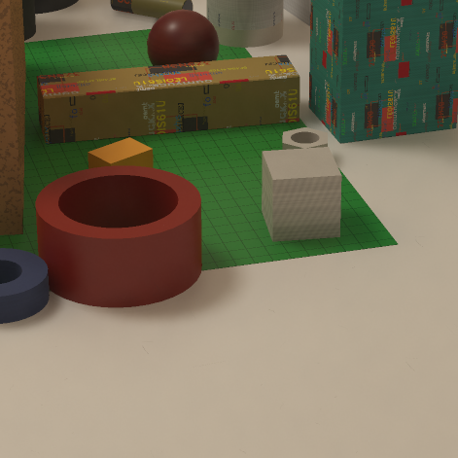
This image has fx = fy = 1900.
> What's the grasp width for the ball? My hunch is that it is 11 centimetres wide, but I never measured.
Around 5.3 centimetres
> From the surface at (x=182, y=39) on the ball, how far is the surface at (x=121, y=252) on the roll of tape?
Around 34.3 centimetres
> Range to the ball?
Around 146 centimetres
